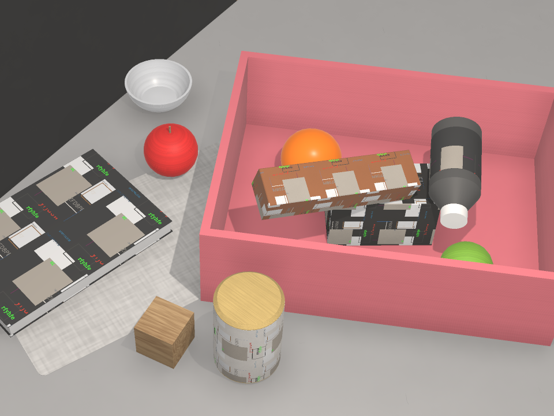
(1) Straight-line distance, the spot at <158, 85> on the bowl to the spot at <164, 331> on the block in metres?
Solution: 0.434
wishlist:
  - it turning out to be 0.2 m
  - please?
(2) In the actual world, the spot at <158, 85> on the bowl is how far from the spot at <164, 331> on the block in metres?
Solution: 0.434
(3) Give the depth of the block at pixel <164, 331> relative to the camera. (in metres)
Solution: 1.135
